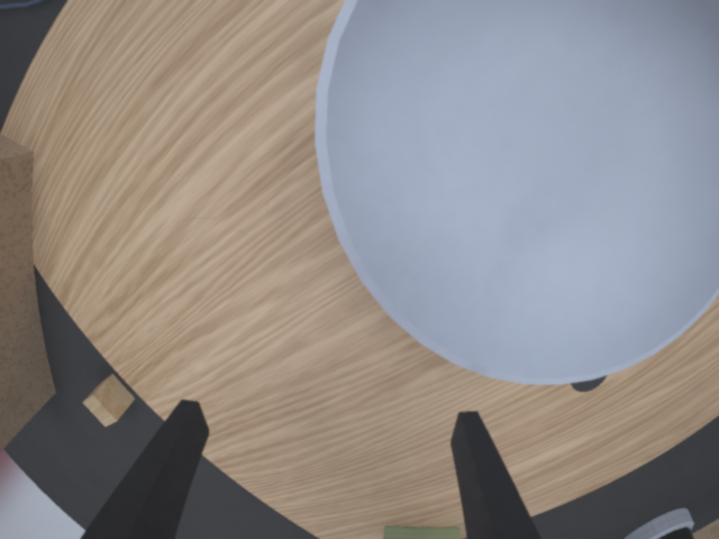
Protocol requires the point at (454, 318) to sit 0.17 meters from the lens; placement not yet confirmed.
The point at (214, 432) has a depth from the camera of 0.2 meters.
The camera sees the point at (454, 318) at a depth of 0.12 meters.
